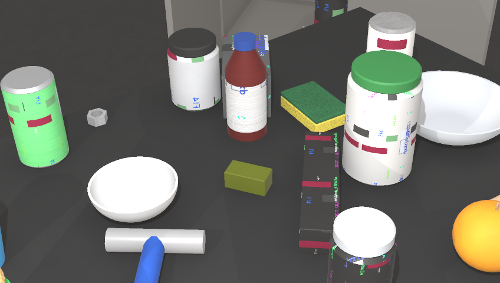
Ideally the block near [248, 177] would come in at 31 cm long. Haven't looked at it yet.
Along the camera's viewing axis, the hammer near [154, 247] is 77.4 cm out.
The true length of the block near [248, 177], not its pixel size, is 6.1 cm.
